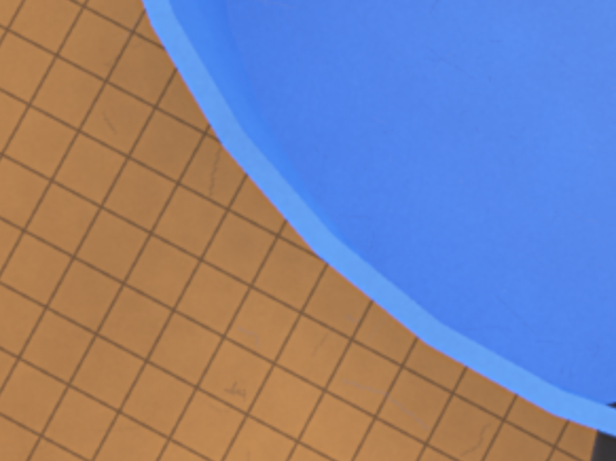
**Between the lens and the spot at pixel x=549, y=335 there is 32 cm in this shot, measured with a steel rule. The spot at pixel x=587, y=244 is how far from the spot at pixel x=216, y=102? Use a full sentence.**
Taking depth into account, the spot at pixel x=216, y=102 and the spot at pixel x=587, y=244 are 10.2 cm apart.

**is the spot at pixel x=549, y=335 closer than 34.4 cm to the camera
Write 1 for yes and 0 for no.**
1

